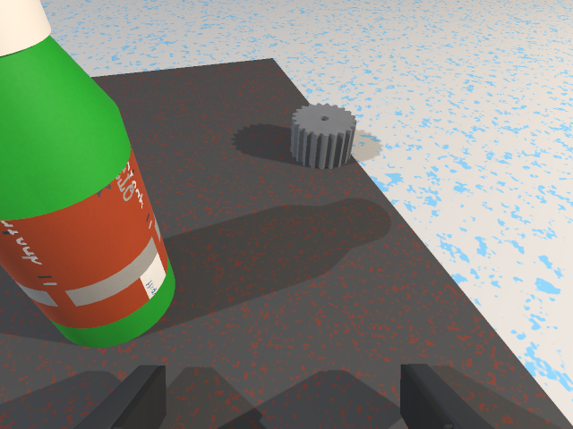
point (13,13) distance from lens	6.9 cm.
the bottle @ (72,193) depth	8.6 cm.
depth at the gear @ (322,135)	19.8 cm.
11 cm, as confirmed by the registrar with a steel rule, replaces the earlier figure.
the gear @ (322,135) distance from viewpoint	11 cm.
